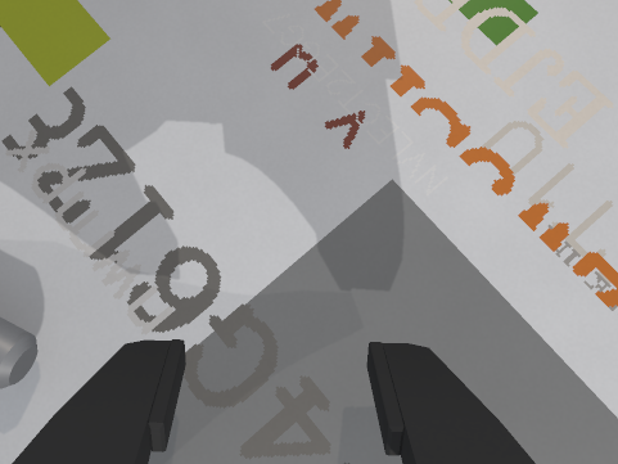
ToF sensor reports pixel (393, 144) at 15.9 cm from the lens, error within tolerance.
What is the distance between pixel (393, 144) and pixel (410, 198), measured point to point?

1.6 cm

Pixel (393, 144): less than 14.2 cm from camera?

no

